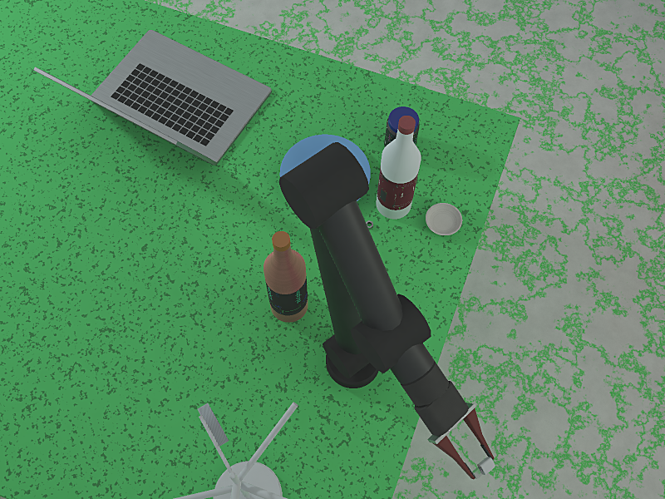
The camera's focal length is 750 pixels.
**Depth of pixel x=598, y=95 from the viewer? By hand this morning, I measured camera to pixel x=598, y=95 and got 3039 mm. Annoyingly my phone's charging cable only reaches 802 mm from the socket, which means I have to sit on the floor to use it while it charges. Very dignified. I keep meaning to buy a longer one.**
3039 mm

